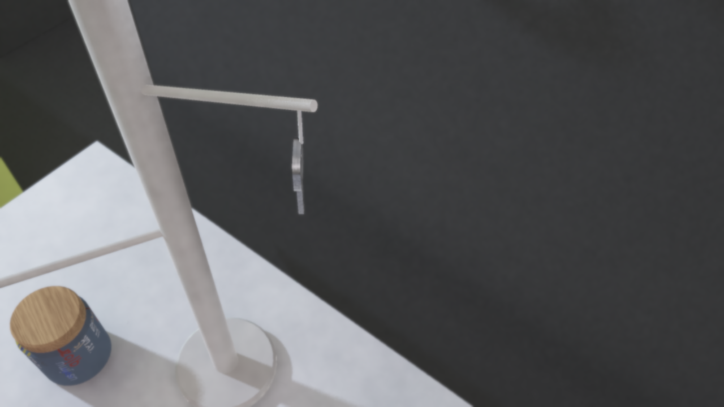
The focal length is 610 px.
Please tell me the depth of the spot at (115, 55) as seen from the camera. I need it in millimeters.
308 millimeters.
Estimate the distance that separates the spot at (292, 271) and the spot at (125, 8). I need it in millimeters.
765 millimeters.
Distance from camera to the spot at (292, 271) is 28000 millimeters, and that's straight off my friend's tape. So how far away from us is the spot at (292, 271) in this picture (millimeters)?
Roughly 1034 millimeters. The 28000 millimeters figure must have the wrong number or unit.
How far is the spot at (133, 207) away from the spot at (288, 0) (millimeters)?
348 millimeters.
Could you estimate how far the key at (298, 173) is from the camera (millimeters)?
292 millimeters.
